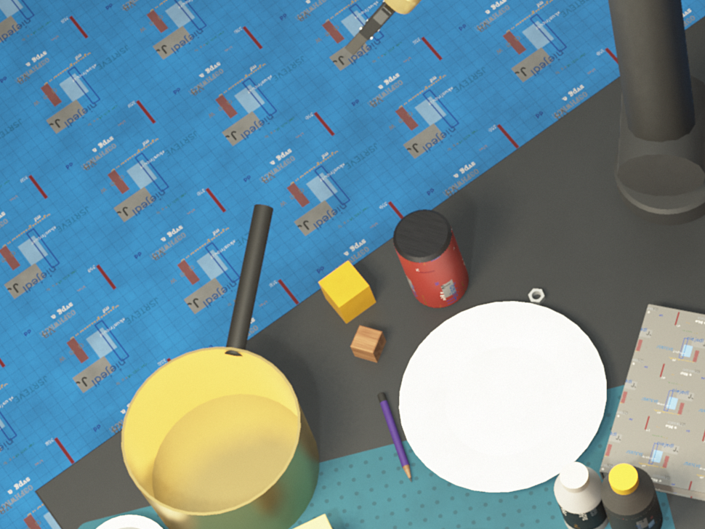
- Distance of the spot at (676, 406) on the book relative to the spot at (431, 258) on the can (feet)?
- 1 foot
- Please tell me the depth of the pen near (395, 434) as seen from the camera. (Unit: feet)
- 11.6 feet
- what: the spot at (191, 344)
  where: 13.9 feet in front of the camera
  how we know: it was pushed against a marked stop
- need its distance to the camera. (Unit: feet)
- 13.9 feet
